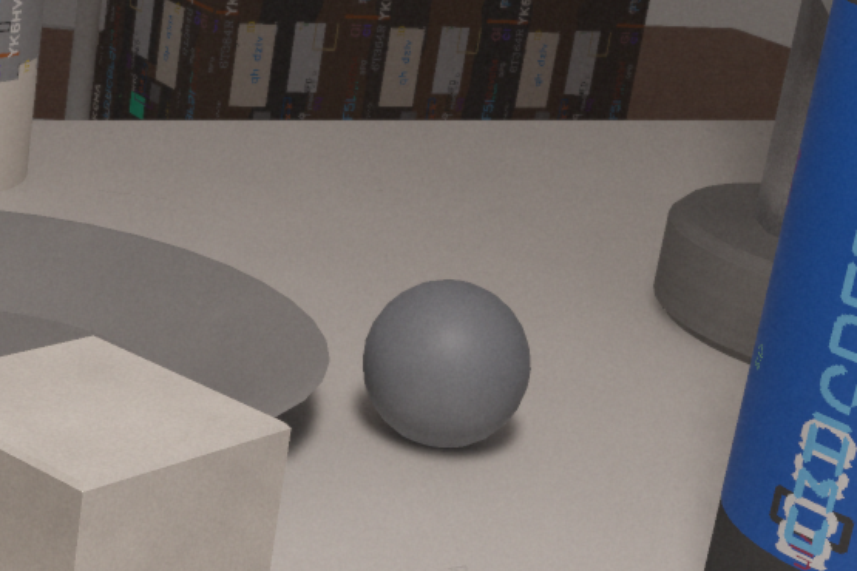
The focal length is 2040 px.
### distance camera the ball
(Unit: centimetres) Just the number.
52.3

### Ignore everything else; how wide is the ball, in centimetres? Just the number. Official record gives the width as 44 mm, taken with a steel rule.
4.4

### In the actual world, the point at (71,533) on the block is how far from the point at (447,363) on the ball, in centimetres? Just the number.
18.2

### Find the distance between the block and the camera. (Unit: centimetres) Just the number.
36.1

